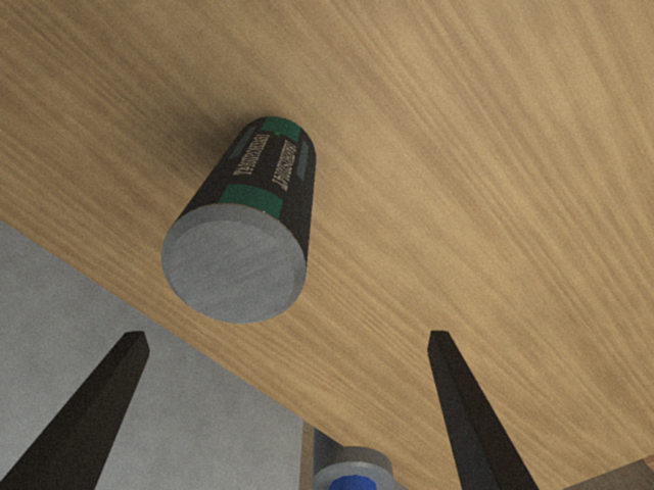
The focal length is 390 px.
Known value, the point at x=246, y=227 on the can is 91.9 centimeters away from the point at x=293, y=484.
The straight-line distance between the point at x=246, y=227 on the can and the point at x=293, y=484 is 91.9 centimeters.
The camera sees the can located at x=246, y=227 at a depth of 15.2 centimeters.
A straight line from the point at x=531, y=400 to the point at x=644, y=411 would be 13.3 centimeters long.
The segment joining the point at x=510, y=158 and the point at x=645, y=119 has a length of 9.4 centimeters.
